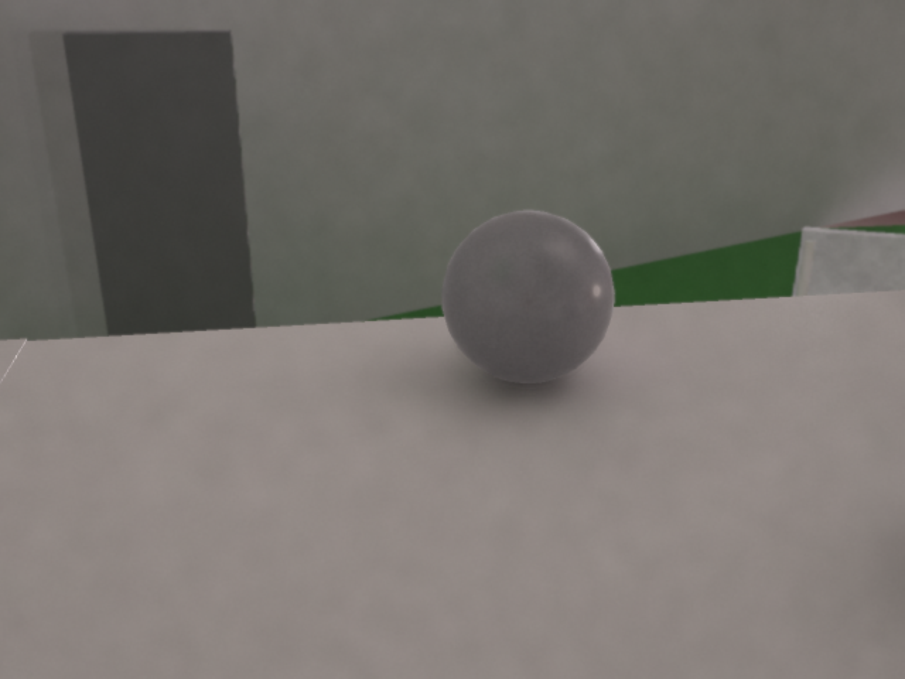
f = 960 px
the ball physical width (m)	0.04
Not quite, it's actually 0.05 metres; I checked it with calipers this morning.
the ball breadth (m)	0.05
